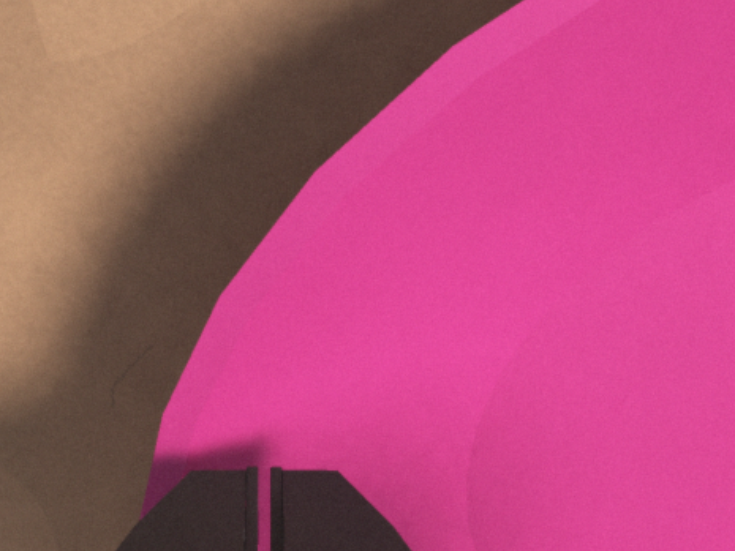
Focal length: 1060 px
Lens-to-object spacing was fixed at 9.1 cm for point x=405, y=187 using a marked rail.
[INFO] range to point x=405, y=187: 9.1 cm
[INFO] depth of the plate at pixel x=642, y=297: 12.1 cm
